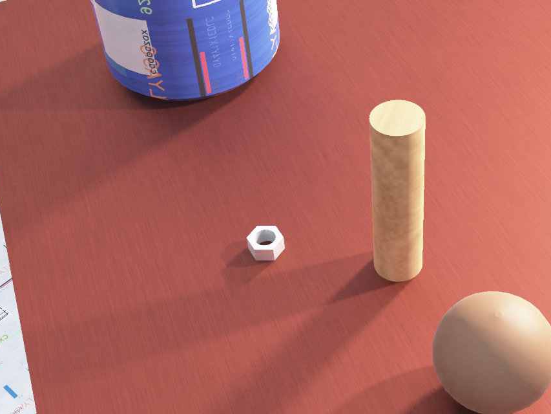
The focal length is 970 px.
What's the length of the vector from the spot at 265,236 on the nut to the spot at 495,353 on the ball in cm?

12 cm

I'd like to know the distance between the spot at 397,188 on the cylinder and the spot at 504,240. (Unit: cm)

7 cm

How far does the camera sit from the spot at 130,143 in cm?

44 cm

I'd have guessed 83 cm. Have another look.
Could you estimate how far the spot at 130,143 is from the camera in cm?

44 cm

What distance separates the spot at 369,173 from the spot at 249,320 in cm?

9 cm

